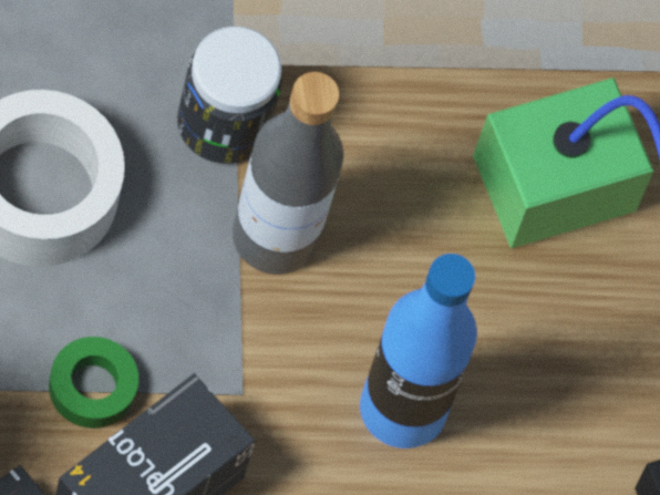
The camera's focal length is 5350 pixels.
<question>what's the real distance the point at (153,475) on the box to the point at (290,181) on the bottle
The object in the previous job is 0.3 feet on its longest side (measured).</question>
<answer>0.7 feet</answer>
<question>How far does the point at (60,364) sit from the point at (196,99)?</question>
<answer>0.7 feet</answer>
